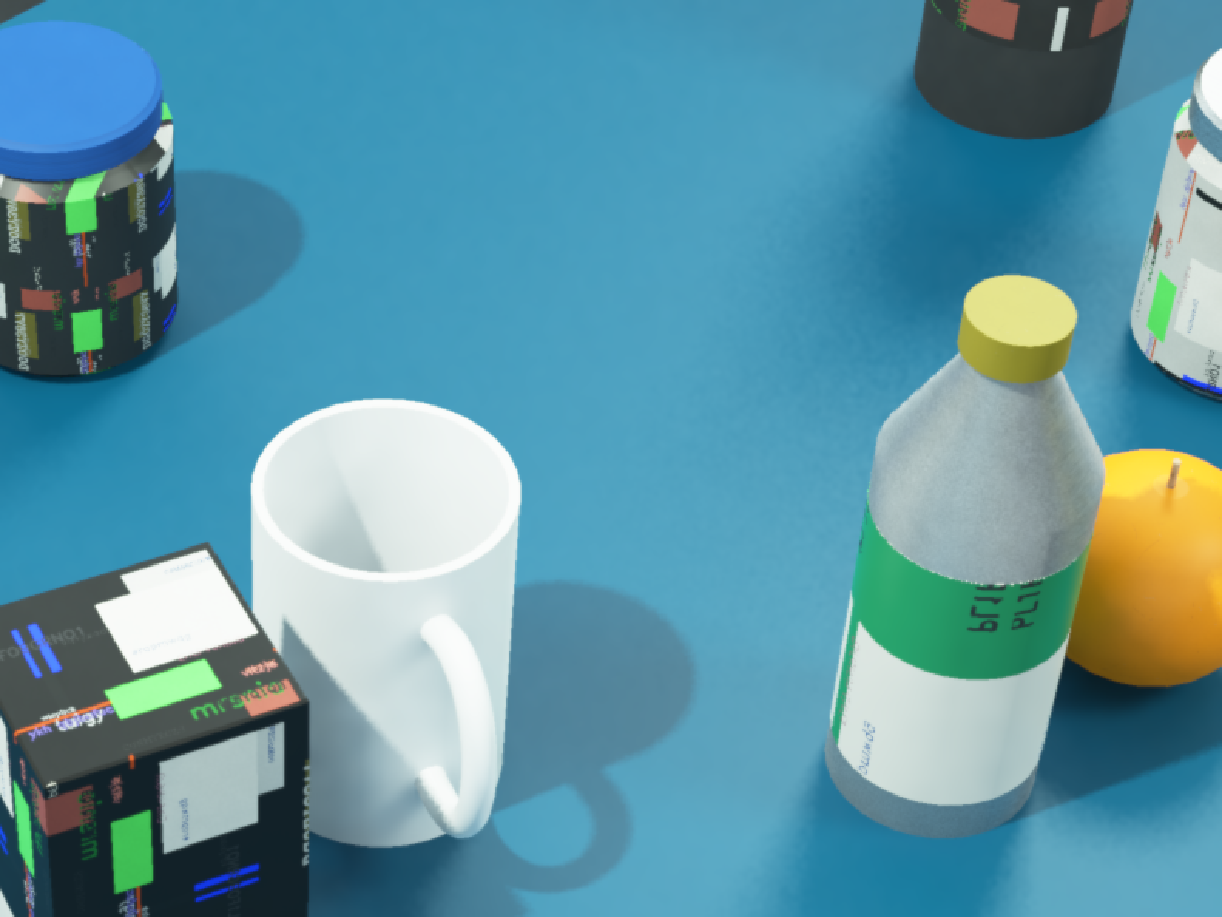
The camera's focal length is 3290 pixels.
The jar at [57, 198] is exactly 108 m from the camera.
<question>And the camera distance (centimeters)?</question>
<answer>It looks closer to 108cm, so I'd double-check that 108 m.</answer>
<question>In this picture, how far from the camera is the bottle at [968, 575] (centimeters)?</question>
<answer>About 91.4cm.</answer>
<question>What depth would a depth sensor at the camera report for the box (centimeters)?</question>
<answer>About 85.7cm.</answer>
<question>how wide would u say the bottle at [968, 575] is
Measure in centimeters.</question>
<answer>About 6.2cm.</answer>
